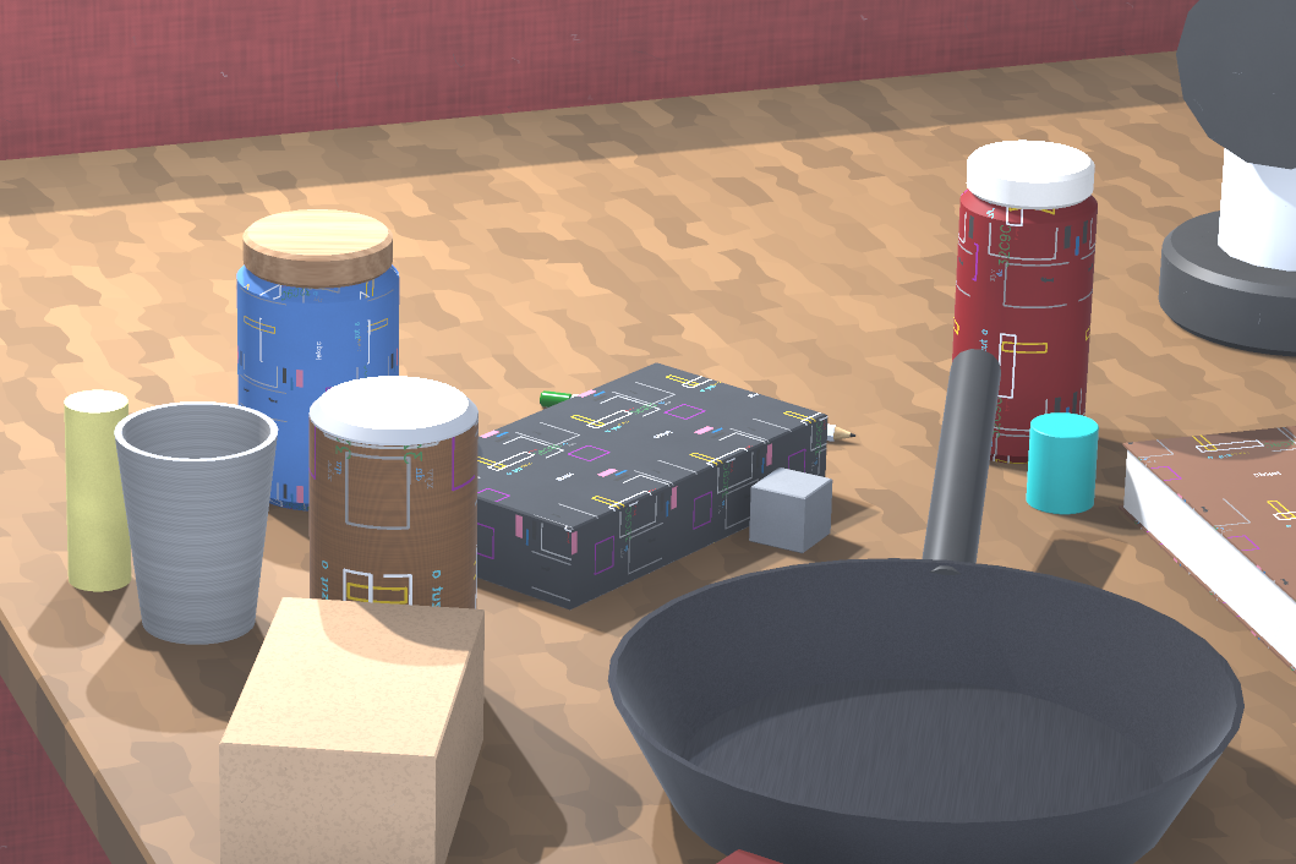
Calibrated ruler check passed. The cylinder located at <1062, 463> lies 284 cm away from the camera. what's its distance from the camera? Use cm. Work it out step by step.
Distance from the camera = 284.0 cm (from the question)
No estimate is needed, so the answer is 284.0 cm.
